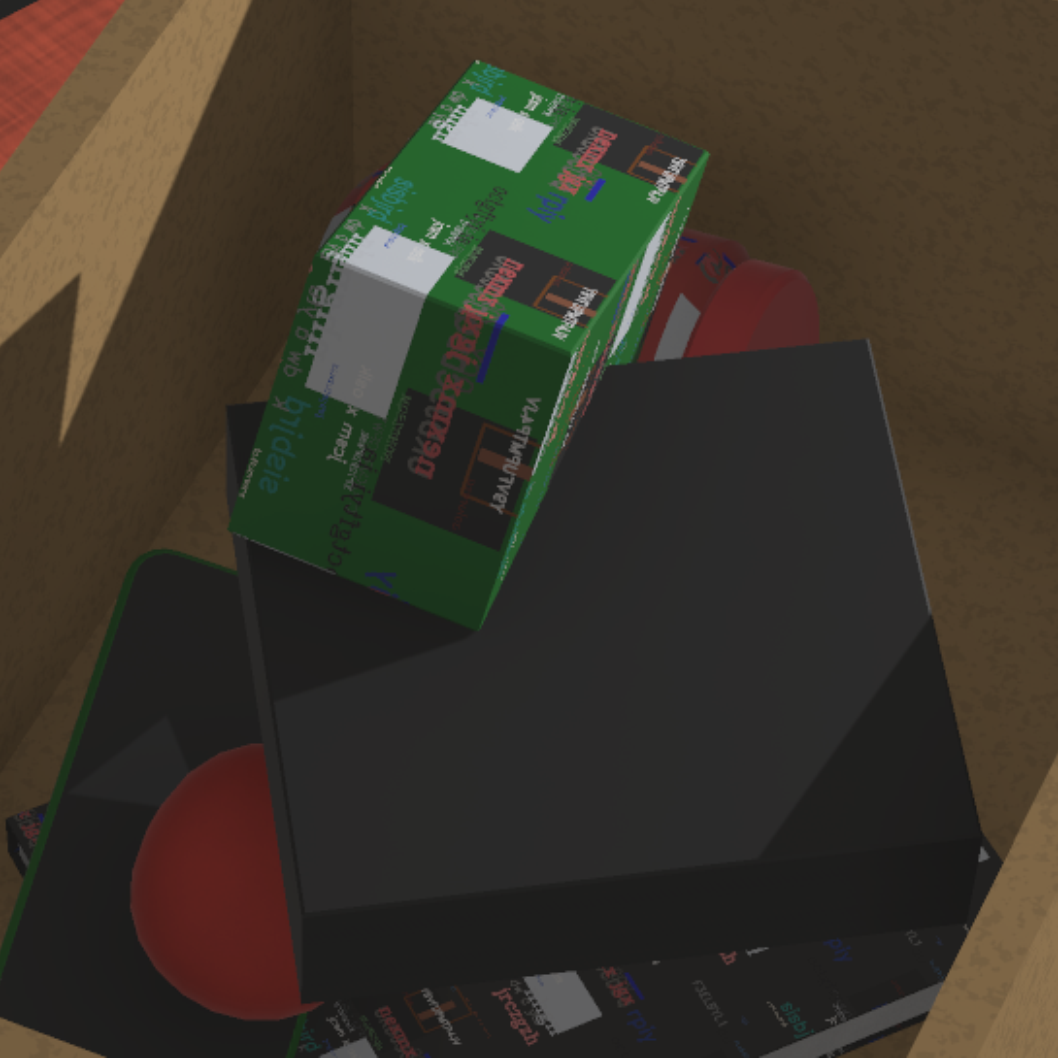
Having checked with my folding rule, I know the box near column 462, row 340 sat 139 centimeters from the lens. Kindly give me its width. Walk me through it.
Depth ≈ 139.0 cm (as stated)
Opposite edges: (308, 277), (592, 391)
Span in the image = √((592 - 308)² + (391 - 277)²) = 306 px
Focal length ≈ 5820 px
Physical span = depth × span in the image / focal length = 139.0 × 306 / 5820 = 7.3 cm
